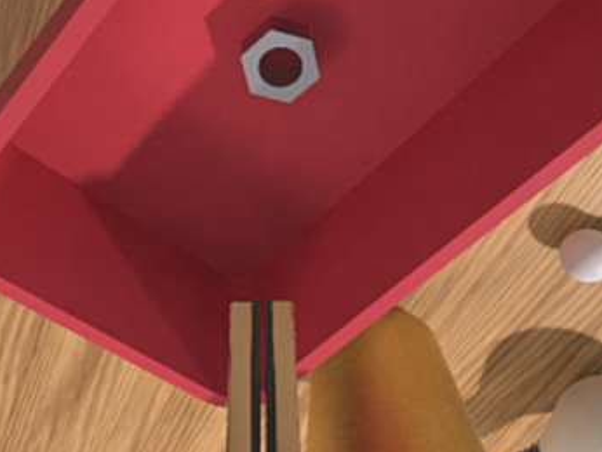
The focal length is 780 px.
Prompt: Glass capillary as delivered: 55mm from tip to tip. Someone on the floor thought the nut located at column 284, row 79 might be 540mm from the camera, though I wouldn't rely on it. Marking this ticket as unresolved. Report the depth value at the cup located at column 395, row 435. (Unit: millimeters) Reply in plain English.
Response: The camera is 310mm from the cup located at column 395, row 435.

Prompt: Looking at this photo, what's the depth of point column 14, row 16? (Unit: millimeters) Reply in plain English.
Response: Somewhere near 279mm.

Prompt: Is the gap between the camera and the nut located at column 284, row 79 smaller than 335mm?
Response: yes

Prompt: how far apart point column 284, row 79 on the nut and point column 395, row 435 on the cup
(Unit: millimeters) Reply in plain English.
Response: It comes to 144mm.

